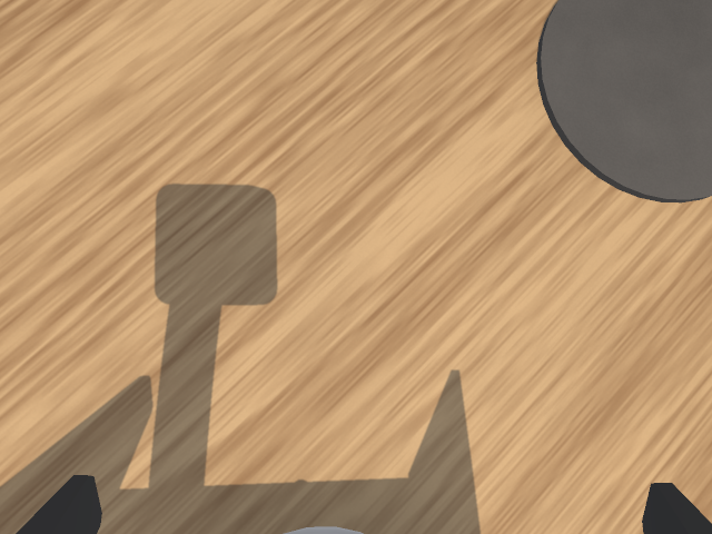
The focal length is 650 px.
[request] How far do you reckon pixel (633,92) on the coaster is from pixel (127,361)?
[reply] 8.2 in
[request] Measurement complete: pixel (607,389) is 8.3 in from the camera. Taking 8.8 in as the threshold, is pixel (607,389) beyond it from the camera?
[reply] no
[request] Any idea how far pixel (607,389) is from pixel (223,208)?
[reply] 5.4 in
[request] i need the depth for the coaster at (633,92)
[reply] 9 in
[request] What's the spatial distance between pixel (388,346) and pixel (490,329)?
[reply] 1.3 in
